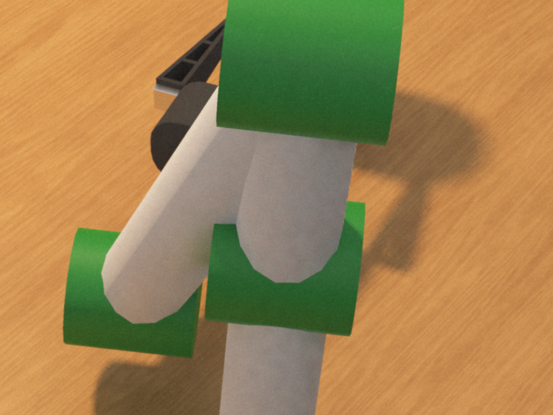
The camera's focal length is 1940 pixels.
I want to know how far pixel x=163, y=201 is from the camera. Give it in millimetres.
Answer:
961 millimetres
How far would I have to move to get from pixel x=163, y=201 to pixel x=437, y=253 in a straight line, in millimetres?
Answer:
346 millimetres
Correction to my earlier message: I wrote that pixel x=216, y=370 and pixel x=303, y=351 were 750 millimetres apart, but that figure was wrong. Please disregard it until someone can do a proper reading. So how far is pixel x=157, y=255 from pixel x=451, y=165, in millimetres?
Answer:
385 millimetres
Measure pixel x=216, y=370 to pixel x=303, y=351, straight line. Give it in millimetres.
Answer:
198 millimetres
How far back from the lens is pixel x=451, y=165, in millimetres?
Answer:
1333 millimetres
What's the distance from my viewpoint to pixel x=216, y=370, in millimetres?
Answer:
1173 millimetres
